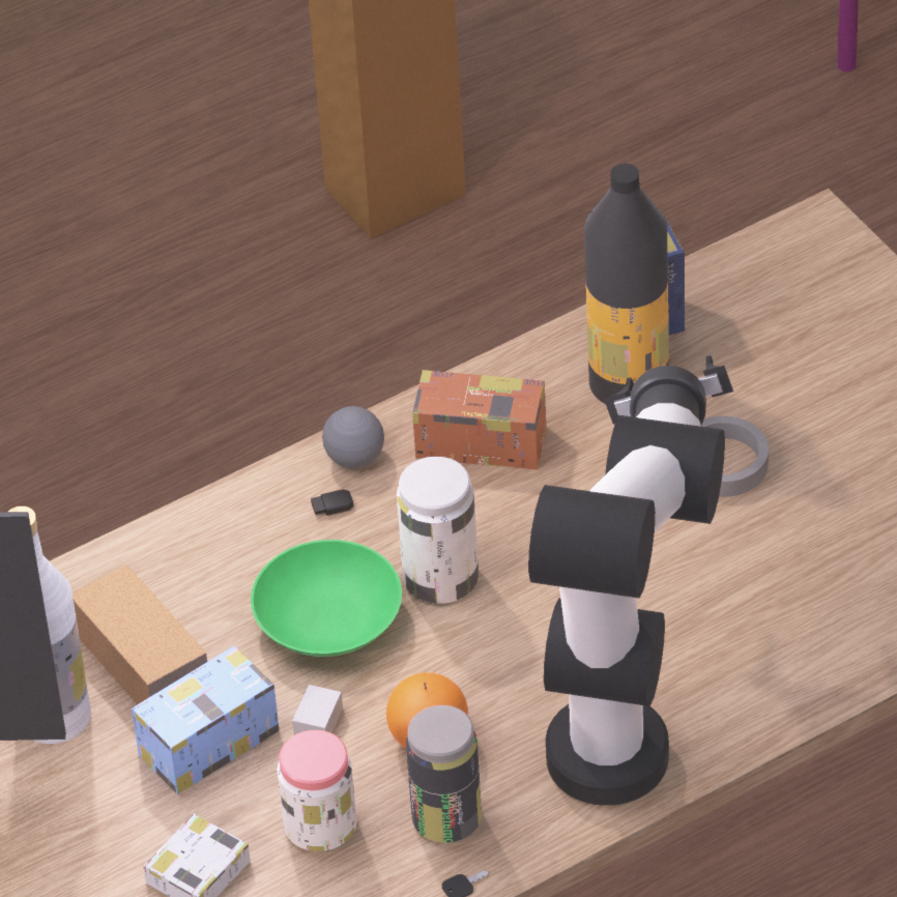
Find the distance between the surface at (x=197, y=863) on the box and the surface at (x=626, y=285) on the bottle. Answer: Roughly 0.79m
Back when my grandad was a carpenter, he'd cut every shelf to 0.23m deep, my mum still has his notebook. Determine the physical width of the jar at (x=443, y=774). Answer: Roughly 0.07m
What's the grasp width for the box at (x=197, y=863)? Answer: Roughly 0.09m
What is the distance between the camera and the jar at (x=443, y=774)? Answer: Roughly 4.26m
